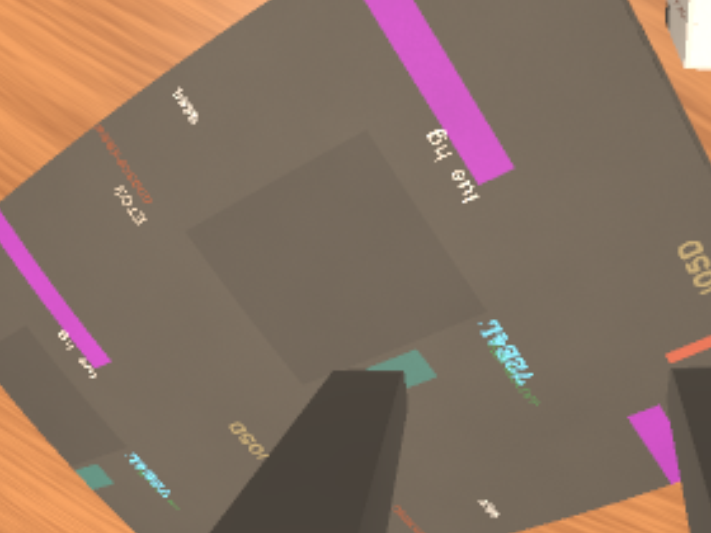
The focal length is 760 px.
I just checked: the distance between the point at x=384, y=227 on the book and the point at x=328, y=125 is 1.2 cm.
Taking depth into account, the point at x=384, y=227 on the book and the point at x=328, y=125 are 1.2 cm apart.
